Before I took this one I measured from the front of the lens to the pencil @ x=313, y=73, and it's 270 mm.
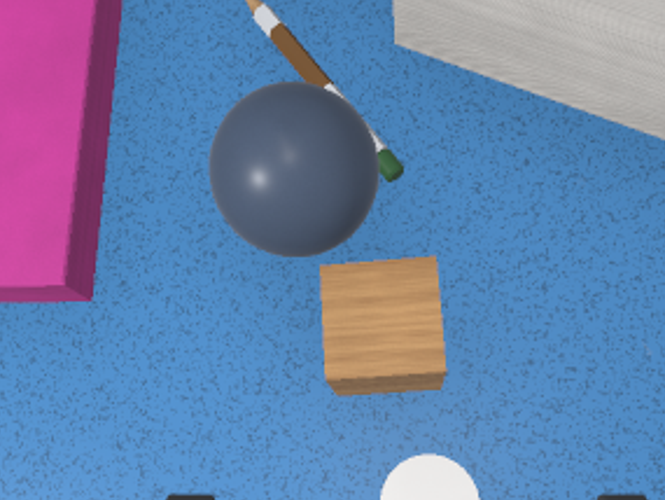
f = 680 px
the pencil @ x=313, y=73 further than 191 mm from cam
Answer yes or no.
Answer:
Yes
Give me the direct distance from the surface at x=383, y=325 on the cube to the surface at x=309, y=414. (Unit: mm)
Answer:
51 mm
